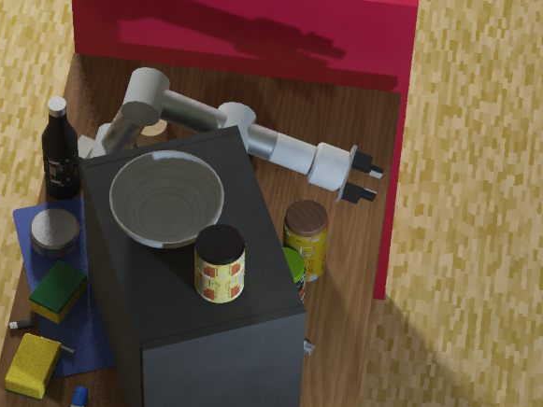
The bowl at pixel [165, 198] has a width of 17 cm.
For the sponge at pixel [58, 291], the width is 6 cm.
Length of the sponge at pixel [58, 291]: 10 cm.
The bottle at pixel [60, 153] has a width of 6 cm.
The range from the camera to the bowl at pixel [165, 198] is 395 cm.
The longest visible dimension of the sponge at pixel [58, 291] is 10 cm.
